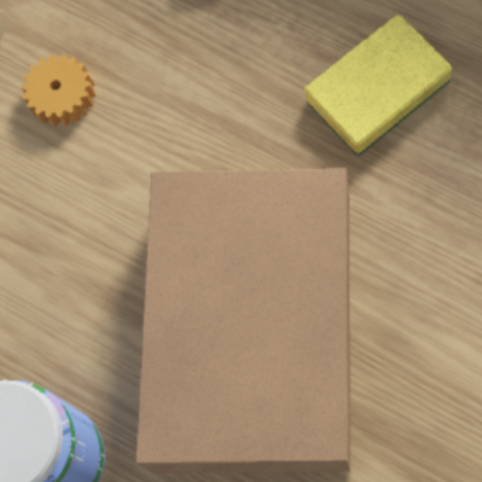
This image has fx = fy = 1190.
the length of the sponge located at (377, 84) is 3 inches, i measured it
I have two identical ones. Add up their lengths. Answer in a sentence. That would be 6 inches.
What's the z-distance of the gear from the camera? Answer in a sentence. It's 27.8 inches away.
